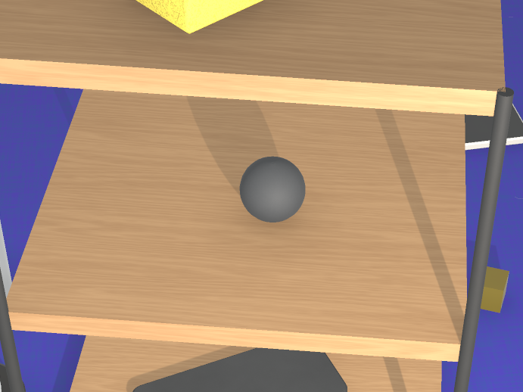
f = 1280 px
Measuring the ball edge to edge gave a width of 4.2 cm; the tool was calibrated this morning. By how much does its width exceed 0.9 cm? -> 3.3 cm.
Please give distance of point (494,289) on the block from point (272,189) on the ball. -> 30.7 cm.
